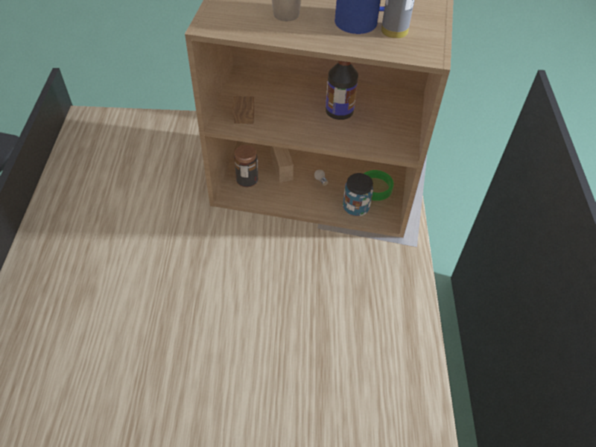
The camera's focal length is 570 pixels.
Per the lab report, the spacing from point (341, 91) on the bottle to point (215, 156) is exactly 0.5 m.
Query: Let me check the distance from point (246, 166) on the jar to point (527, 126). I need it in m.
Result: 1.1
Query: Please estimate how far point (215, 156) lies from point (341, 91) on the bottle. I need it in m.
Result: 0.5
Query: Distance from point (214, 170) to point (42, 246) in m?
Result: 0.6
